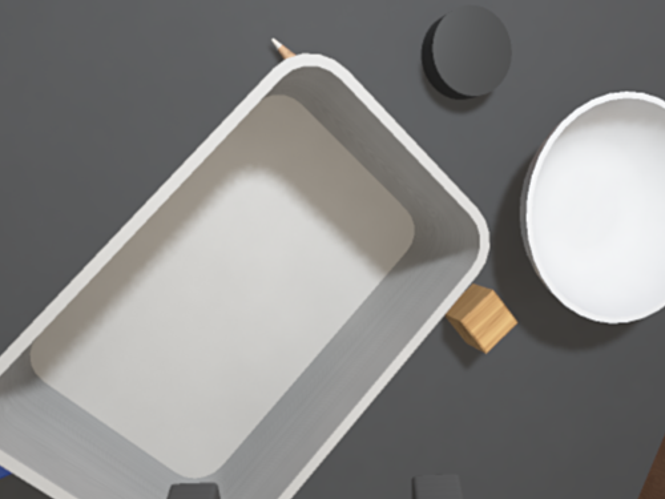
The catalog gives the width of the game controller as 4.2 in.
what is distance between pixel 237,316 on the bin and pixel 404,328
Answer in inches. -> 3.7 in
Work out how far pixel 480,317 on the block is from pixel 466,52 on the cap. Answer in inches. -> 5.6 in
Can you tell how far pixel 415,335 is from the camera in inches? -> 9.9 in
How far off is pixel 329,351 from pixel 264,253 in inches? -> 2.4 in
